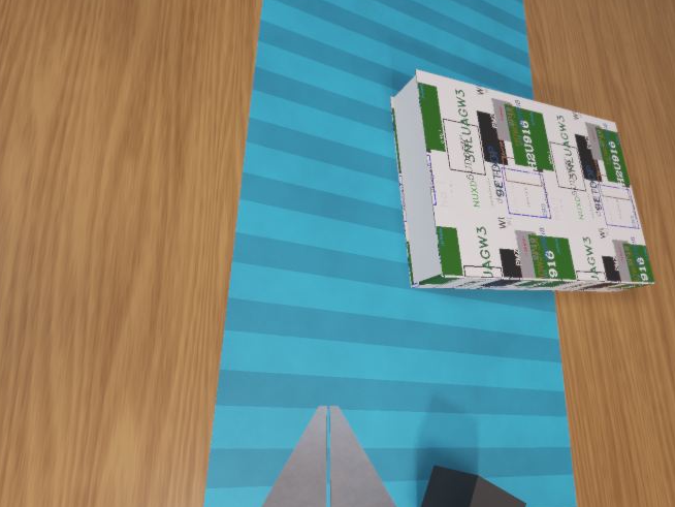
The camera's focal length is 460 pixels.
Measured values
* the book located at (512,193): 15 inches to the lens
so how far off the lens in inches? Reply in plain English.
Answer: Relative to the camera, the book located at (512,193) sits at a depth of 15 inches.
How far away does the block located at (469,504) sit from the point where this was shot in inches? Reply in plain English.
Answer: Relative to the camera, the block located at (469,504) sits at a depth of 11.1 inches.
